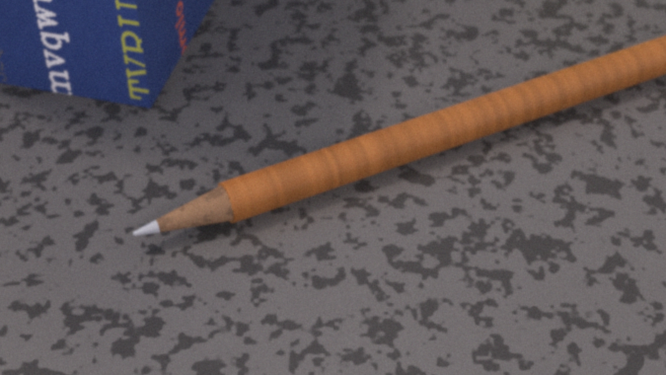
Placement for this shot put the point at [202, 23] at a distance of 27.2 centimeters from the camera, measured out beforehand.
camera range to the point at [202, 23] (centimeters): 27.2
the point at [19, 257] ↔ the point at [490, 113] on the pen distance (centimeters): 9.3
